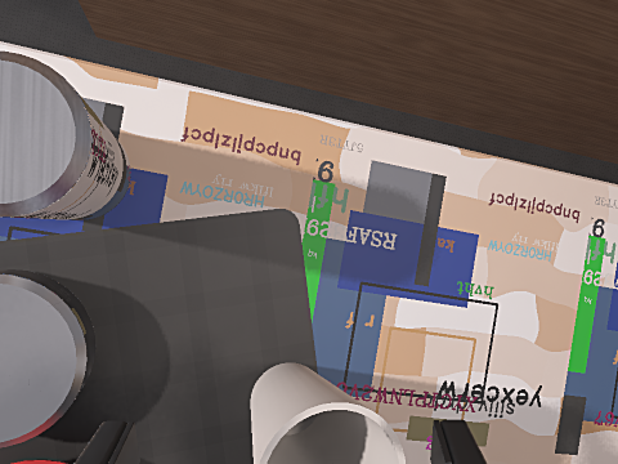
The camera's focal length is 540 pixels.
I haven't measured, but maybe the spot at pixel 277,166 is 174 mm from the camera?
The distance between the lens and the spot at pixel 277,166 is 327 mm.
